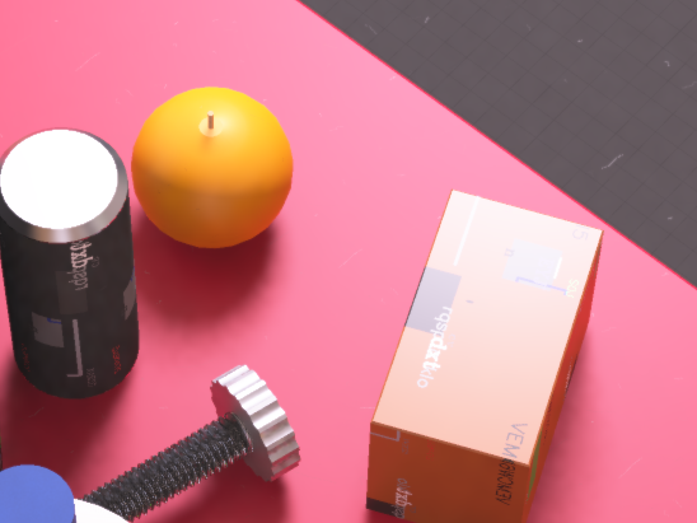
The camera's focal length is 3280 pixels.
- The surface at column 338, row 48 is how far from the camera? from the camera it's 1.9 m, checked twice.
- 1.9 m
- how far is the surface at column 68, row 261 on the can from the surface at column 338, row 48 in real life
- 0.3 m
